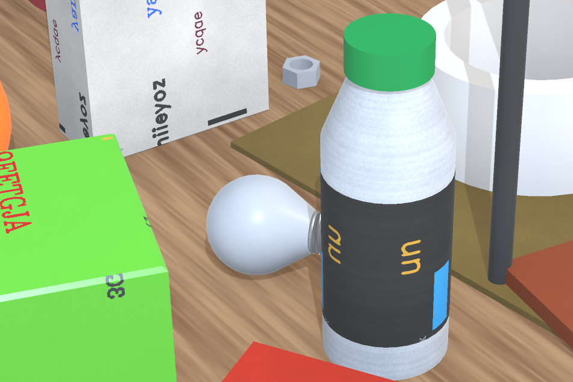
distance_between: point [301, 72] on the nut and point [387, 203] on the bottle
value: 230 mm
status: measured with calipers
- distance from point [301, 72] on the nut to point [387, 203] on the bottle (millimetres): 230
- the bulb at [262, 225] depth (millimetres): 612
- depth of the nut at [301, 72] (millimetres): 760
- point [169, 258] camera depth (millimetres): 648
